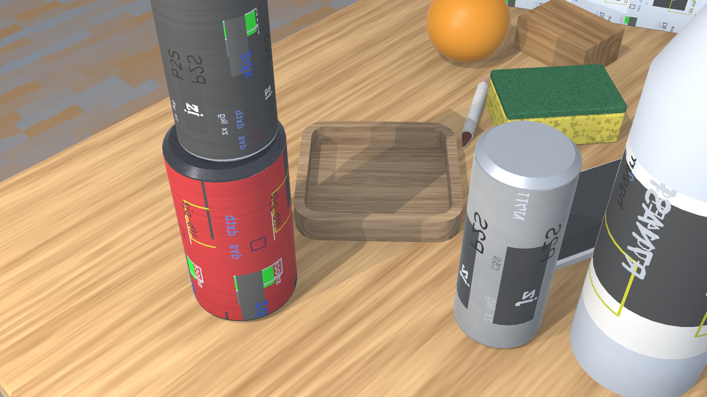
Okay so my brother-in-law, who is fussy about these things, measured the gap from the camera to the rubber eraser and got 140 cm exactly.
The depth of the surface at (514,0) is 74.9 cm.
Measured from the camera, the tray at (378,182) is 56.3 cm away.
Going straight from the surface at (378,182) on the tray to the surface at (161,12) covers 25.4 cm.
